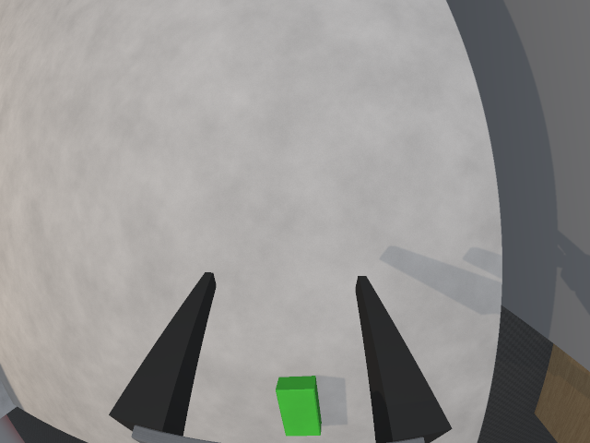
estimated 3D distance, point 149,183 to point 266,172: 0.117 meters.
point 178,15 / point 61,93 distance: 0.185 meters.
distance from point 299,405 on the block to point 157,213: 0.227 meters.
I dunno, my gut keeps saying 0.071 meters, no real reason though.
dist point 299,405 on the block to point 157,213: 0.227 meters.
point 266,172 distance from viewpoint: 0.235 meters.
